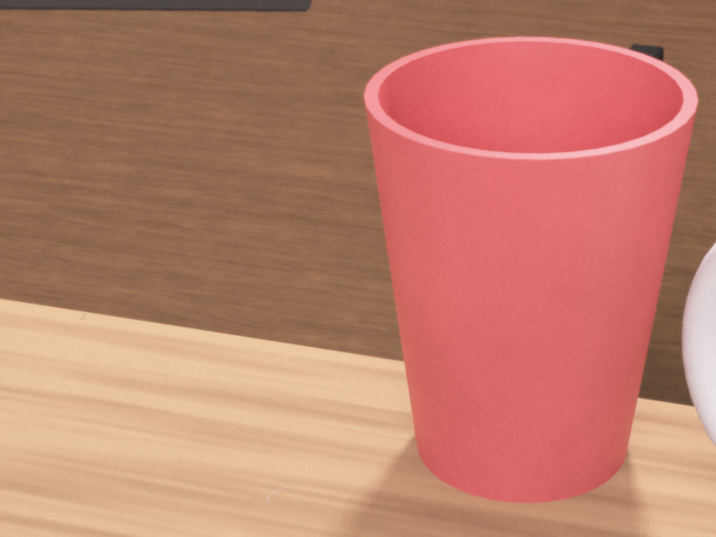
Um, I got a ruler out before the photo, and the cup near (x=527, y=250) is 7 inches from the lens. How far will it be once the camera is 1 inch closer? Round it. 6 inches
